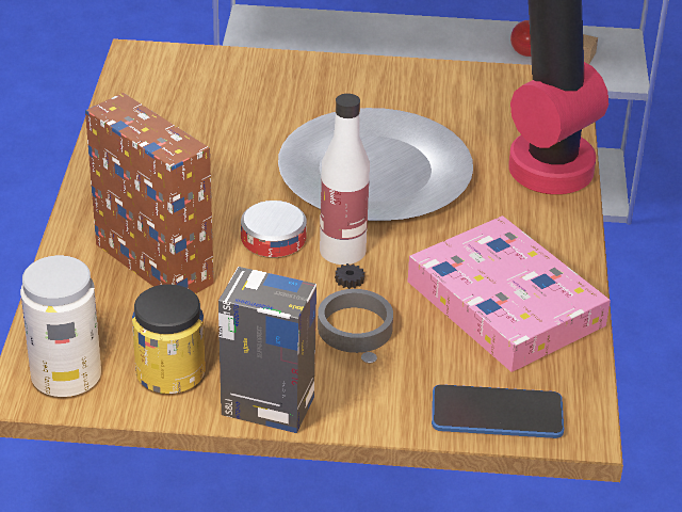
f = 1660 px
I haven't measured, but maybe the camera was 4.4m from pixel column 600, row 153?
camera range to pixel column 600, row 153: 3.8m.
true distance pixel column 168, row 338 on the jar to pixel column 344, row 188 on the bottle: 0.3m.
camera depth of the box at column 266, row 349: 1.8m.
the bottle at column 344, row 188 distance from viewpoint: 2.1m.
